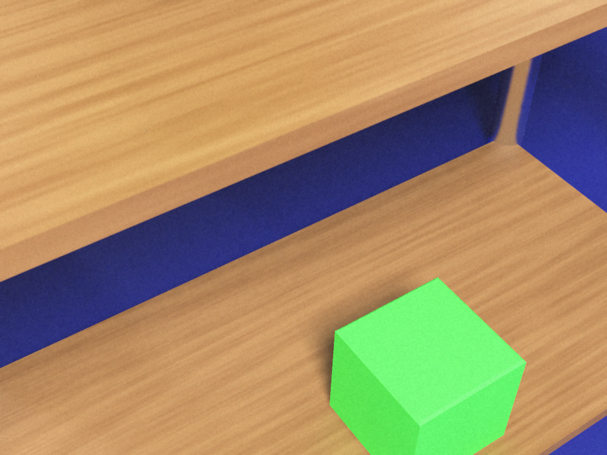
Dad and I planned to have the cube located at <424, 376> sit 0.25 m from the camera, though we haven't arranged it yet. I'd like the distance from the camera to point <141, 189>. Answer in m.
0.15
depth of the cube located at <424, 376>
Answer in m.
0.323
